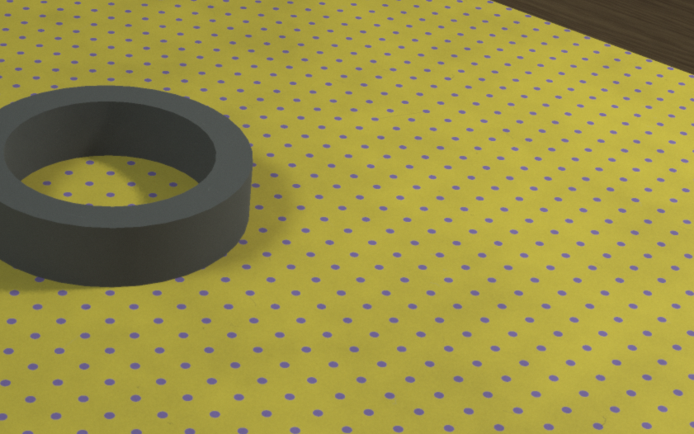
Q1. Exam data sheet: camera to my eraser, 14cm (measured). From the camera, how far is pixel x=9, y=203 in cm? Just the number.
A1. 47.8

